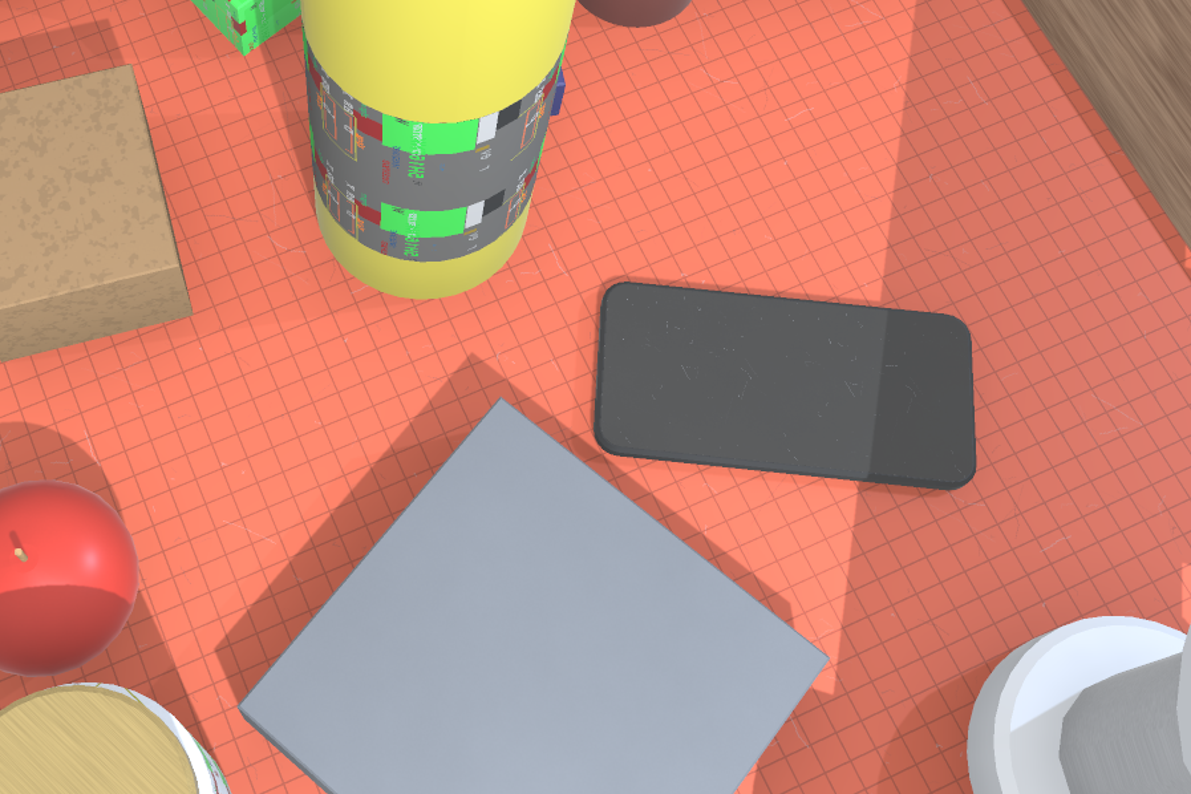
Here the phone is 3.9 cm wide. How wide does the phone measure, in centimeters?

3.9 cm

